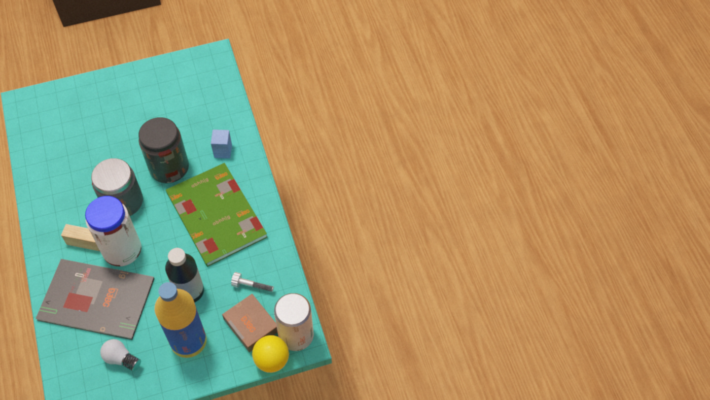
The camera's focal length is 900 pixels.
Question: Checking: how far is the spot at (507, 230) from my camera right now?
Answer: 2.56 m

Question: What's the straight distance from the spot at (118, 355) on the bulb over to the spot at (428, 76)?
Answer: 1.54 m

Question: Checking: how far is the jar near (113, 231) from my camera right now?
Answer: 1.67 m

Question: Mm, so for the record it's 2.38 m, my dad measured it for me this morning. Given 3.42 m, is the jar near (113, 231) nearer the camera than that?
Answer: Yes

